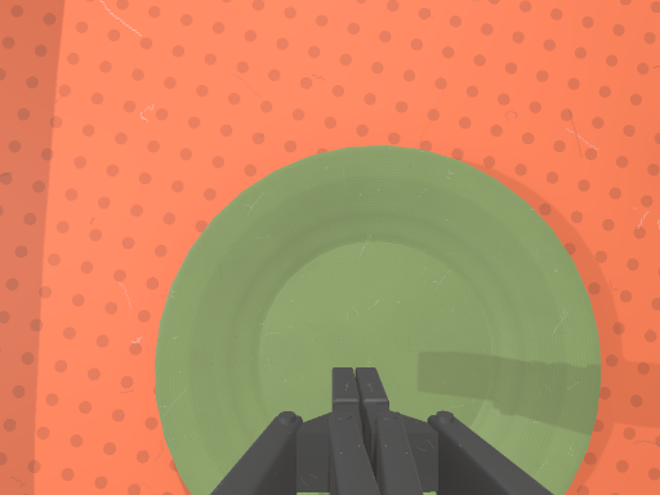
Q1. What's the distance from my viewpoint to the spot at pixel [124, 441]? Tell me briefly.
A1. That's 18.8 cm.

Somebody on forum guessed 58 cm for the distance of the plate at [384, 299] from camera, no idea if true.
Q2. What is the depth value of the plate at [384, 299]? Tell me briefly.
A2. It's roughly 18.8 cm from the lens.

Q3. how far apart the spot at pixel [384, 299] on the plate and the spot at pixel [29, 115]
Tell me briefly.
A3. Straight line: 19.8 cm.

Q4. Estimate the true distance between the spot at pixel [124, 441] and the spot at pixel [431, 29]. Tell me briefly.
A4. The distance is about 25.6 cm.

